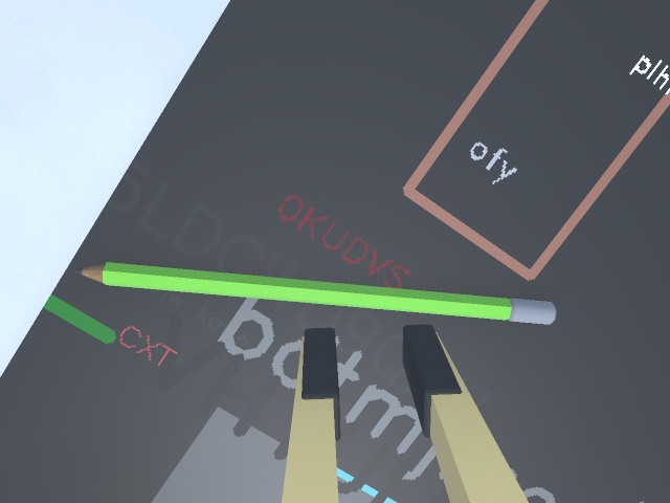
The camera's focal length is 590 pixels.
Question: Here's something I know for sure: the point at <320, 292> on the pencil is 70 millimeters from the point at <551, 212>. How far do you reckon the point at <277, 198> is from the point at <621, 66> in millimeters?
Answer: 101

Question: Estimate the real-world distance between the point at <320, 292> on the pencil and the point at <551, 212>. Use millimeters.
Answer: 70

